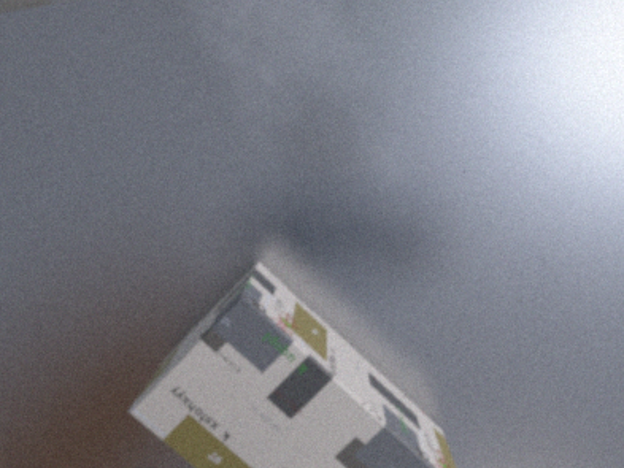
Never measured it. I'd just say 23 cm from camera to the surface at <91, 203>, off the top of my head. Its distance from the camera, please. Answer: 19.4 cm
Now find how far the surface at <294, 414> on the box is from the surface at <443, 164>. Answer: 9.5 cm
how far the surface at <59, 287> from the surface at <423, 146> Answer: 13.8 cm
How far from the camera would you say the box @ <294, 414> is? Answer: 16.4 cm
